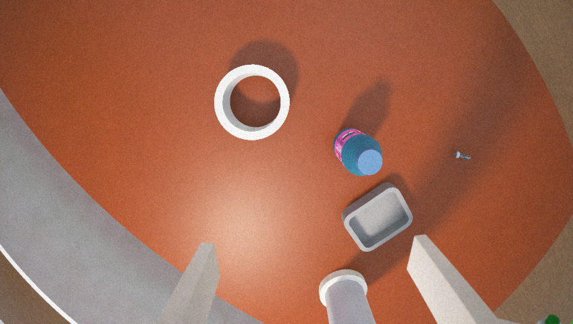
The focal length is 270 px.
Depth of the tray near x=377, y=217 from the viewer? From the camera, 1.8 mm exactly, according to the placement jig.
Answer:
It looks closer to 428 mm, so I'd double-check that 1.8 mm.
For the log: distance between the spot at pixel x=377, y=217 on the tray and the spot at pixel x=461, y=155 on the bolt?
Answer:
The distance is about 180 mm.
